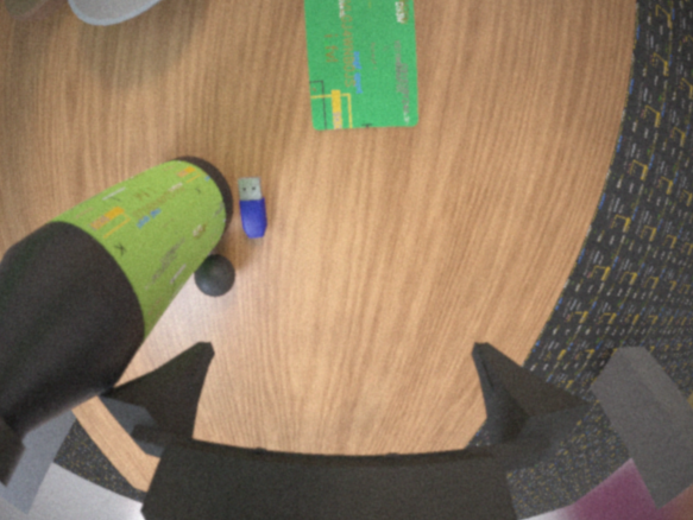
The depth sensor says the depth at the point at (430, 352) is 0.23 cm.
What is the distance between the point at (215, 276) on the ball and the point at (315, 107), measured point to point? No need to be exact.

0.1 m

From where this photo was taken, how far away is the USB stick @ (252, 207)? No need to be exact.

0.17 m

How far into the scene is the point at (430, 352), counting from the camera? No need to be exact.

It looks closer to 0.23 m, so I'd double-check that 0.23 cm.

